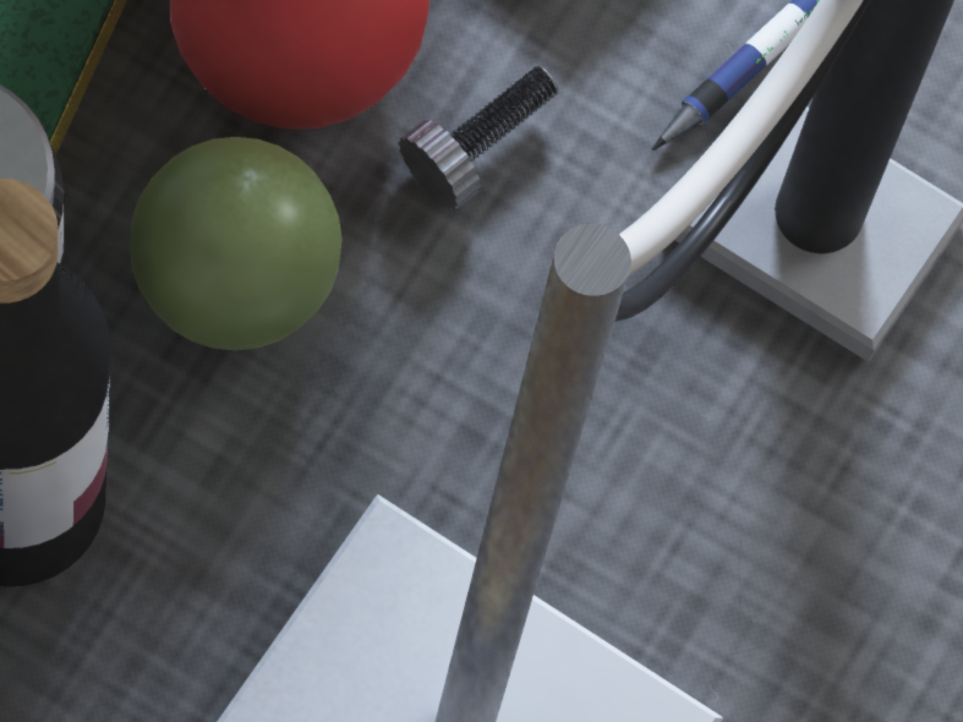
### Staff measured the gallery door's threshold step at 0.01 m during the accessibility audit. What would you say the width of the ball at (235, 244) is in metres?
Around 0.07 m.

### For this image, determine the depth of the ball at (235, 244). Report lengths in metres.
Around 1.58 m.

